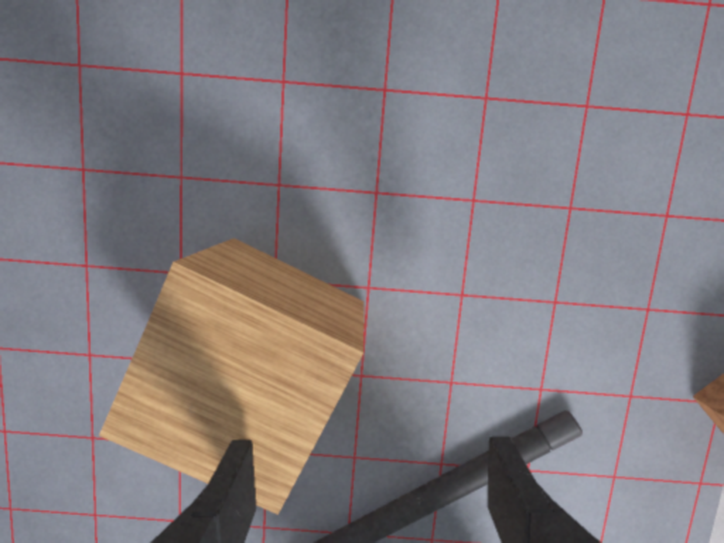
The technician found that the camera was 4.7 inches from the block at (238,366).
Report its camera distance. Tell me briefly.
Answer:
Based on your figure, 4.7 inches.
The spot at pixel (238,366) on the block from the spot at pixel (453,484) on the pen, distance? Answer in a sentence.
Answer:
I get 4.1 inches.
